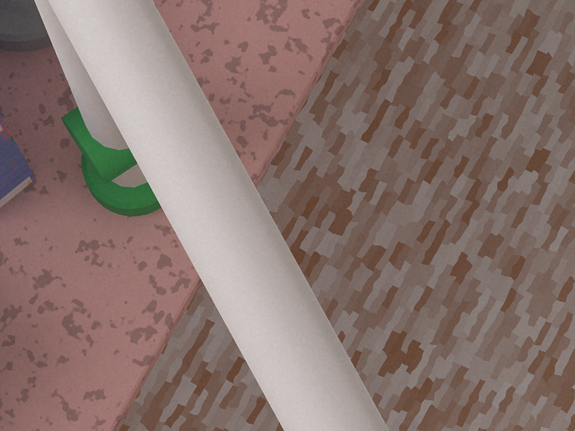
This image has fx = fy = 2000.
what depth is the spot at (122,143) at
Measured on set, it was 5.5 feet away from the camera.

5.5 feet

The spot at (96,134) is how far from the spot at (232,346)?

approx. 3.6 feet

